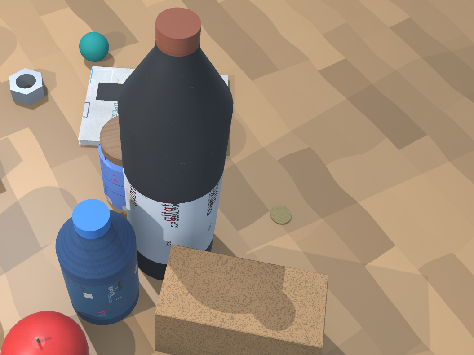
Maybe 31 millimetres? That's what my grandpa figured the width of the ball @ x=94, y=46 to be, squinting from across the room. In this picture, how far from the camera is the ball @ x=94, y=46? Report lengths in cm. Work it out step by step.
True span ≈ 3.7 cm
Endpoints: (79, 46), (108, 46)
Span in the image = 108 − 79 = 29 px
Focal length ≈ 610 px
Depth = focal length × true span / span in the image = 610 × 3.7 / 29 = 77.8 cm
